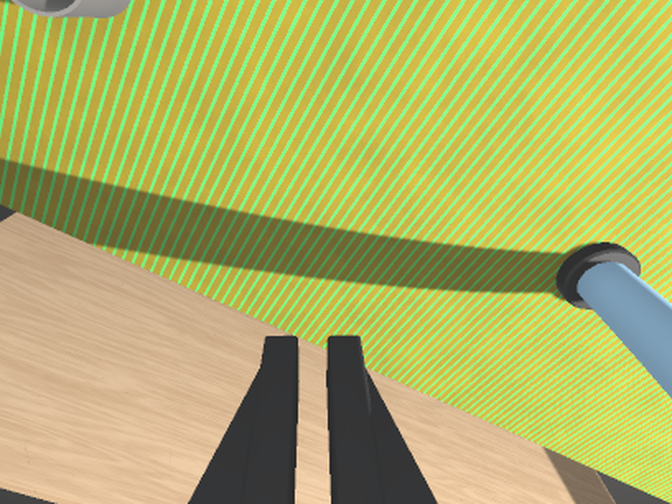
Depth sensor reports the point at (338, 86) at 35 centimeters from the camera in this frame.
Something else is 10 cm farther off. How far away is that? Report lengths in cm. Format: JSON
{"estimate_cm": 45}
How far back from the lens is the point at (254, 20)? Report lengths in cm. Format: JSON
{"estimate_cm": 32.1}
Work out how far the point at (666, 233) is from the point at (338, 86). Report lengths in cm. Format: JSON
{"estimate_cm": 38.8}
